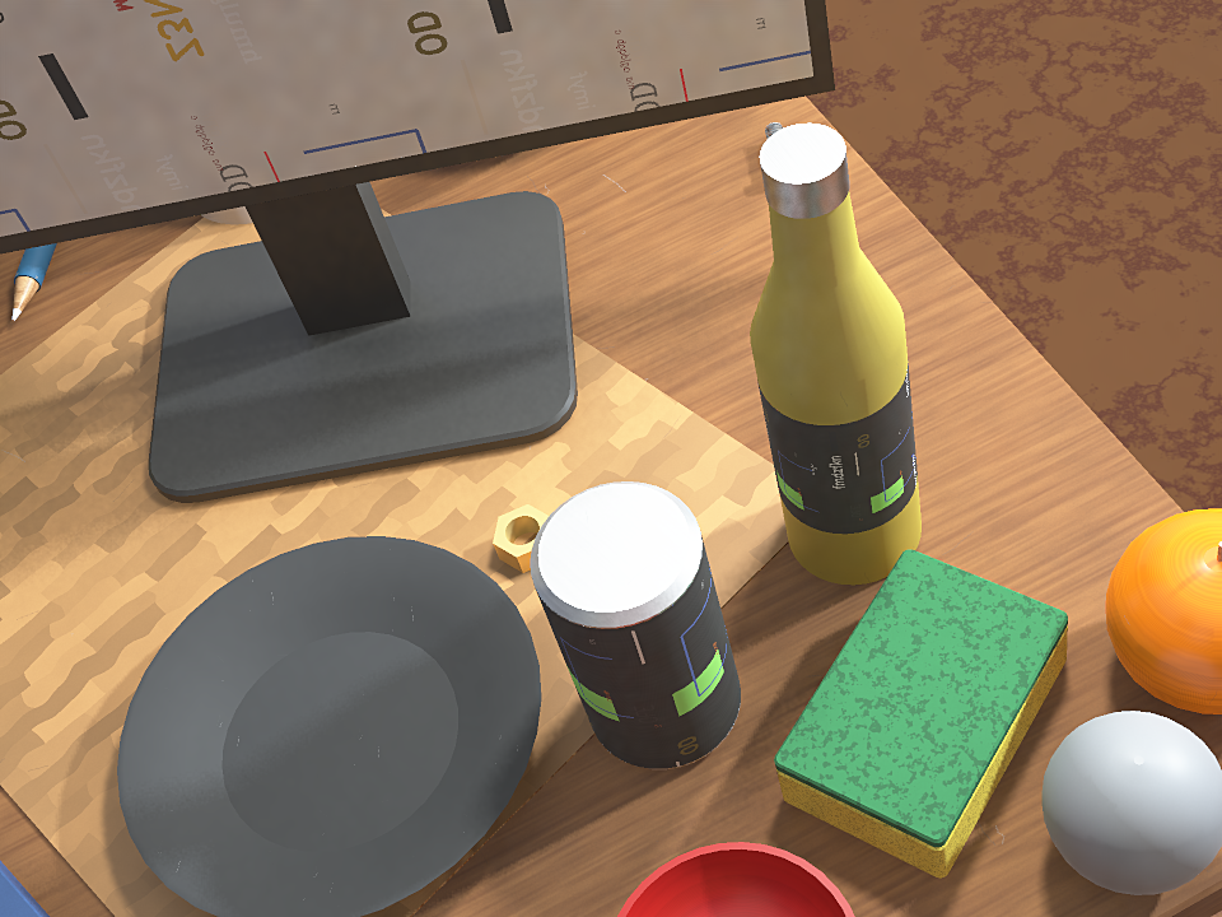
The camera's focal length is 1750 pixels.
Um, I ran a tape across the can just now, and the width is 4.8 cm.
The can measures 4.8 cm across.
